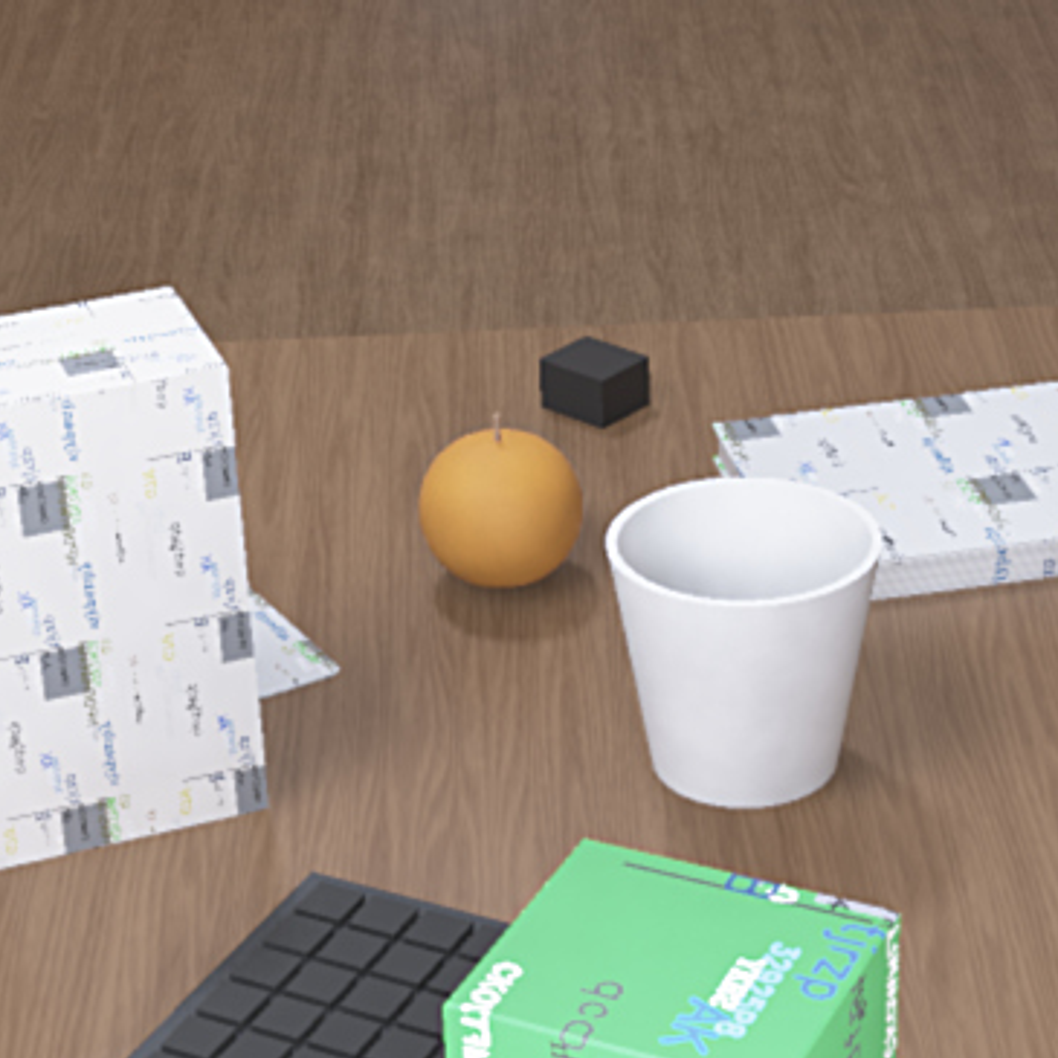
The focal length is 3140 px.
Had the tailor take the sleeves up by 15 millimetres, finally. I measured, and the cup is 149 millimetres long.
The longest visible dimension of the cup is 149 millimetres.
